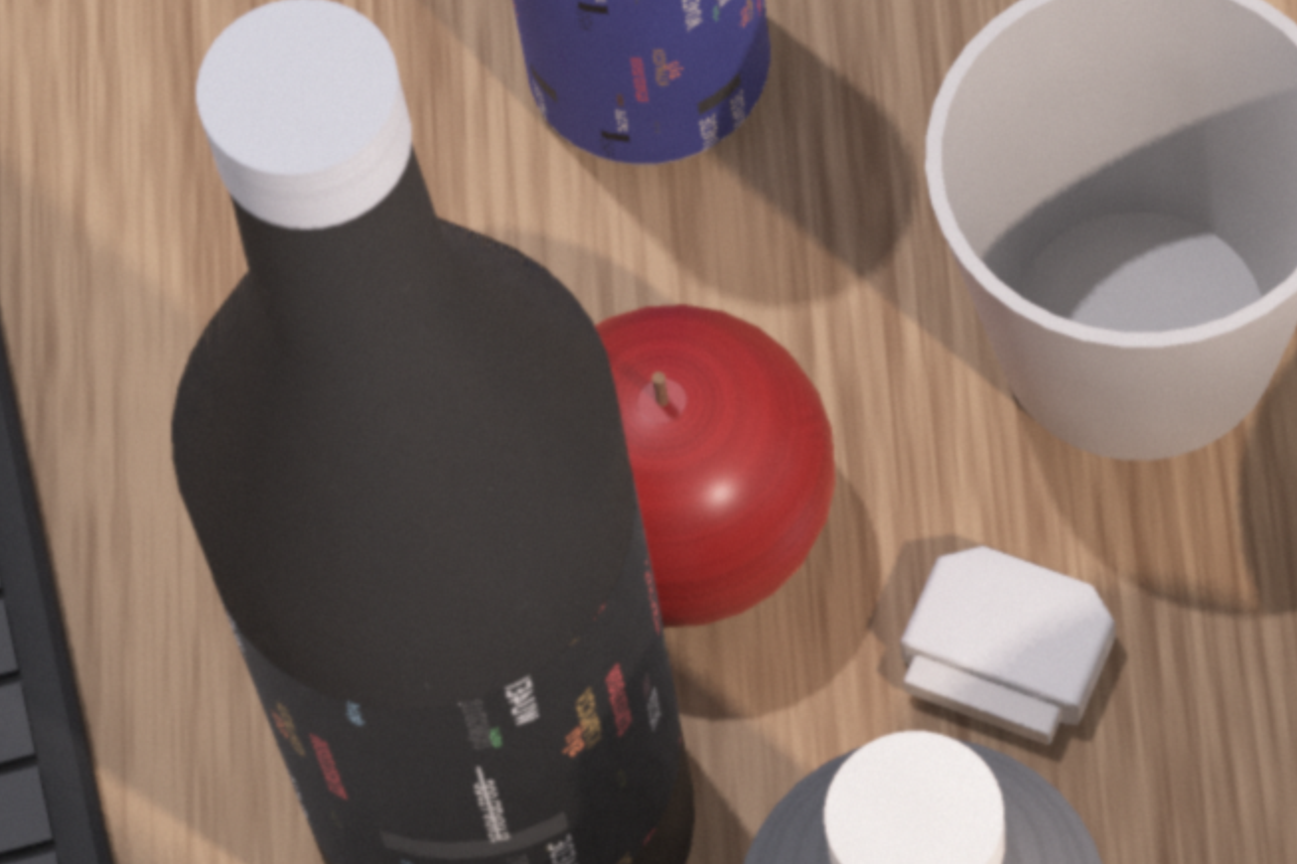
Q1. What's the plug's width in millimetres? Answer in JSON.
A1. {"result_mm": 39}

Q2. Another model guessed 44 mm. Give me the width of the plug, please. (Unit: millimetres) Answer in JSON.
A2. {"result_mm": 39}

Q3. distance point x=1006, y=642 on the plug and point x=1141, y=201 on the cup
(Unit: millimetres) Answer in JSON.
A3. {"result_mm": 107}

